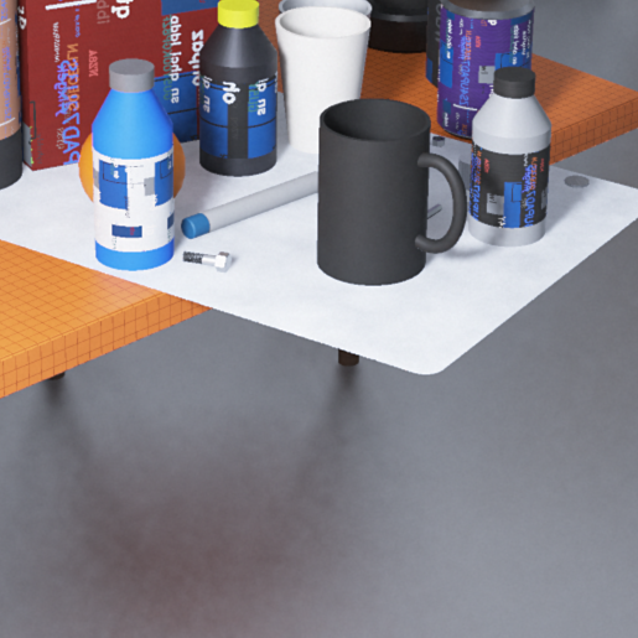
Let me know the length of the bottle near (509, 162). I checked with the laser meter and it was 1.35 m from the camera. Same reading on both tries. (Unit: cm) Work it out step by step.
Distance from the camera ≈ 135.0 cm (given)
Edge pixels: (506, 246), (515, 66)
Size in the image = √((515 - 506)² + (246 - 66)²) = 180 px
Focal length ≈ 2340 px
True size = distance from the camera × size in the image / focal length = 135.0 × 180 / 2340 = 10.4 cm
